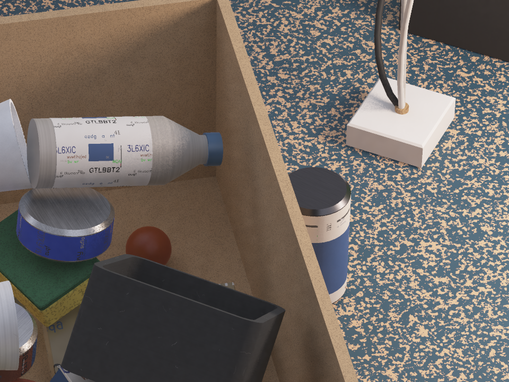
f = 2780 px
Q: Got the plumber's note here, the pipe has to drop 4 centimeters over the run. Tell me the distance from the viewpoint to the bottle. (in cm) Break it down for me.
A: True size ≈ 6.1 cm
Opposite edges: (124, 117), (125, 185)
Size in pixels = √((125 − 124)² + (185 − 117)²) = 68 px
Distance = focal length × true size / size in pixels = 2780 × 6.1 / 68 = 249.4 cm
